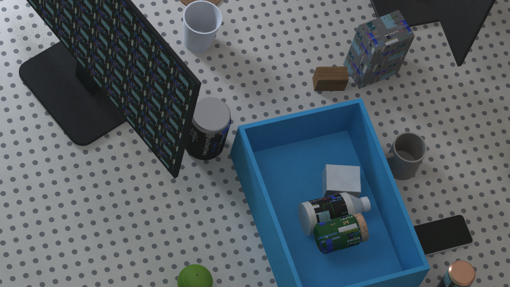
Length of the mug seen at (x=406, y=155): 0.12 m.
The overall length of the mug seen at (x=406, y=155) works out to 0.12 m.
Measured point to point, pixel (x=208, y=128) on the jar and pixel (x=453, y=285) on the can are 0.7 m apart.
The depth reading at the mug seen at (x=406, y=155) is 4.23 m.
